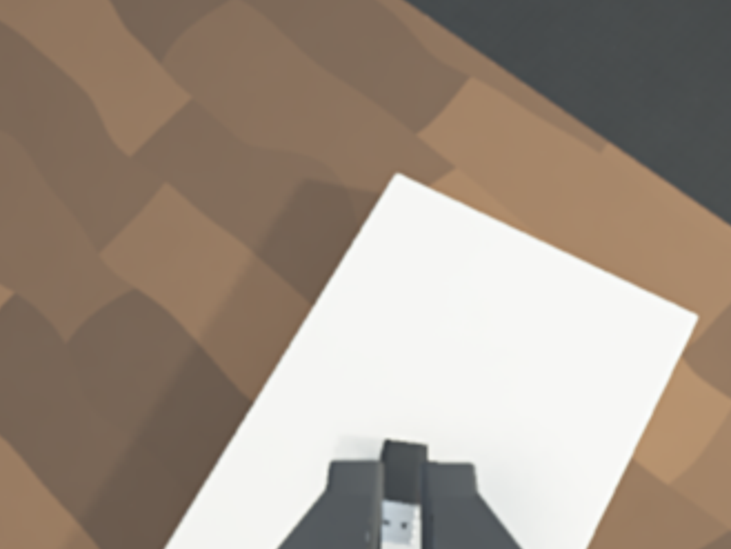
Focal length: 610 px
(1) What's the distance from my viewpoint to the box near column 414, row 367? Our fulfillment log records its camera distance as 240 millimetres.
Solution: 240 millimetres
